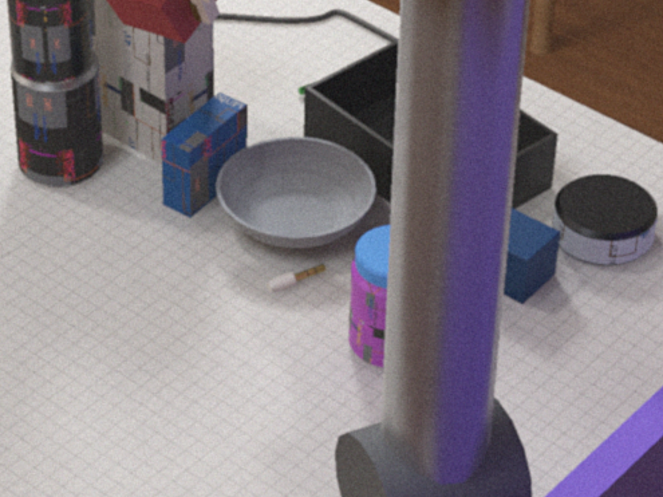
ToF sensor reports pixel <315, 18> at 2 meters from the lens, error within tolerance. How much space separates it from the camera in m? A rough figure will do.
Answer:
Depth: 2 meters.
